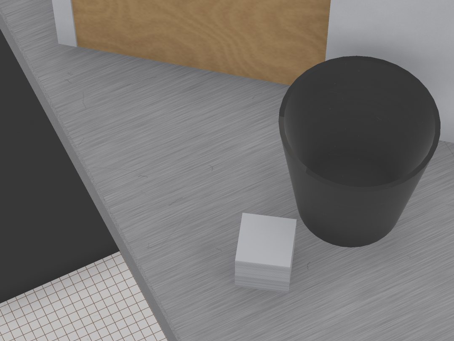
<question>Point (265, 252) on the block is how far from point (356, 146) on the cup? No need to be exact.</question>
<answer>4 inches.</answer>
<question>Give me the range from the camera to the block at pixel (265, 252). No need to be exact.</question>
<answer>36 inches.</answer>
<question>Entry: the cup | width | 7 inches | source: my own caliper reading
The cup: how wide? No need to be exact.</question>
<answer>7 inches.</answer>
